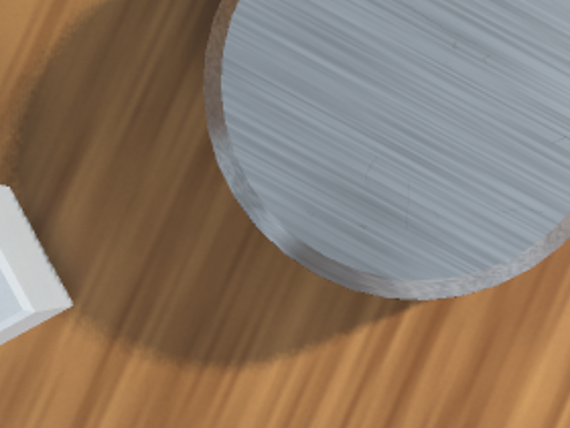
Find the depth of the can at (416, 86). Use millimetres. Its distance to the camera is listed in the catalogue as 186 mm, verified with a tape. The can at (416, 86) is at a depth of 186 mm.
